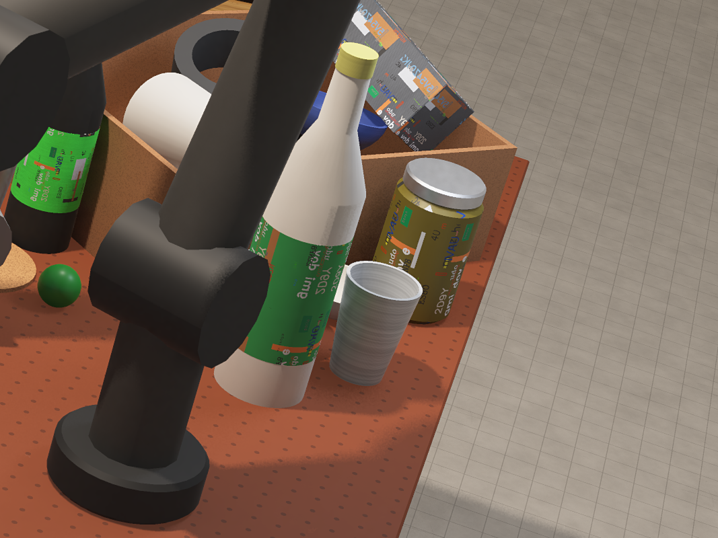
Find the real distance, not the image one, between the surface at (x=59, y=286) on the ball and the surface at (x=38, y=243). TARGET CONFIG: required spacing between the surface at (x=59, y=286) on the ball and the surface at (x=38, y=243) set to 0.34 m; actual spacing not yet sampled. about 0.11 m
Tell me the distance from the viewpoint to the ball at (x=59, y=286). about 2.19 m
